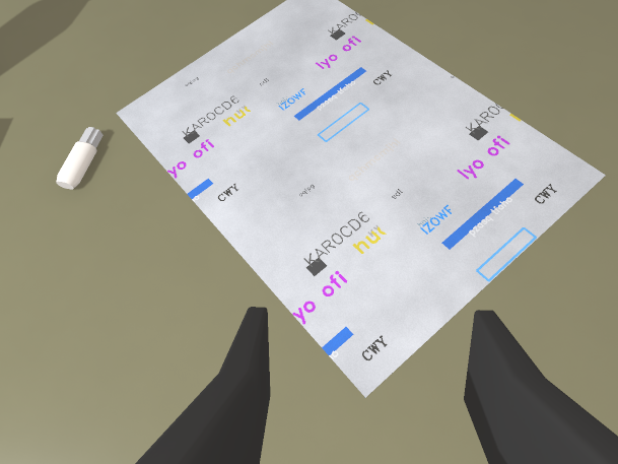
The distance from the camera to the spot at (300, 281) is 32.3 cm.
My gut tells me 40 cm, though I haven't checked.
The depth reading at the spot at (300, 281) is 32.3 cm.
